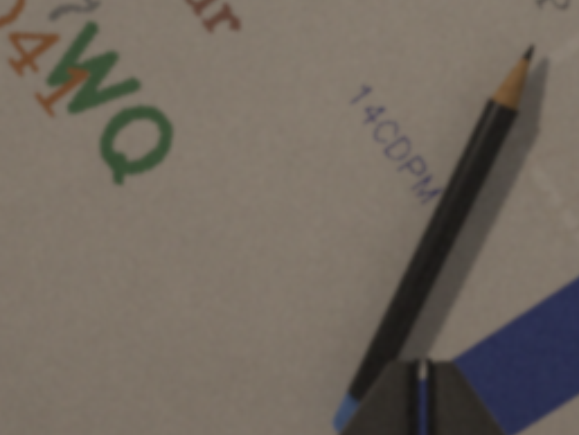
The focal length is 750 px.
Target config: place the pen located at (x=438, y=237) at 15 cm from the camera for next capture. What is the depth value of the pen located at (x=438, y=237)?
approx. 16 cm
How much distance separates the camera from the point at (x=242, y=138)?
approx. 17.2 cm
